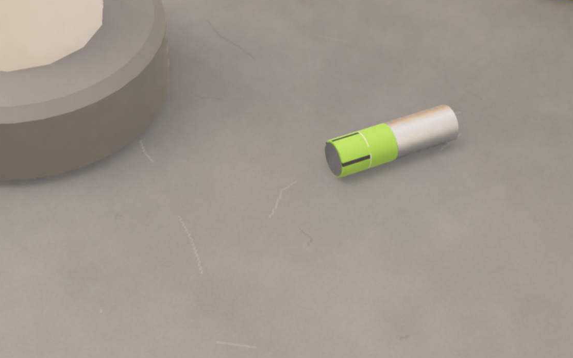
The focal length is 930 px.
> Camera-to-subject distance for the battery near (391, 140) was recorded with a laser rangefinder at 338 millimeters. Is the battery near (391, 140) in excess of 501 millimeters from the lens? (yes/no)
no
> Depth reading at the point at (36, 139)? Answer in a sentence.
The depth is 318 millimeters.
